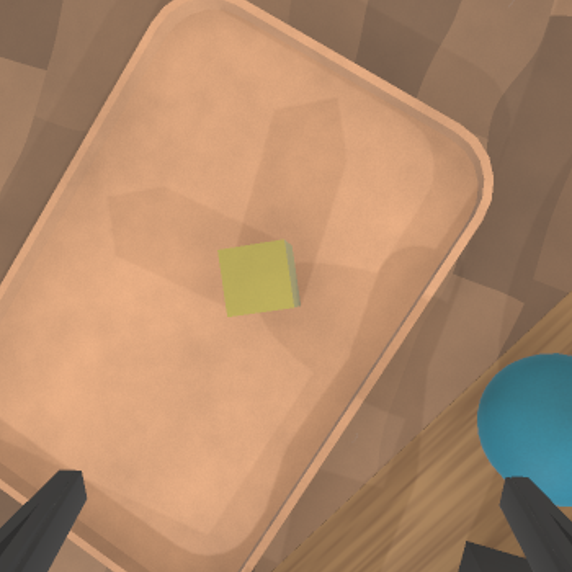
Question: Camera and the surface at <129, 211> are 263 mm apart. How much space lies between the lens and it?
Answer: 263 mm

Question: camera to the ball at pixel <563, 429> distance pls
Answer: 178 mm

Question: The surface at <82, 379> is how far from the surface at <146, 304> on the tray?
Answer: 56 mm

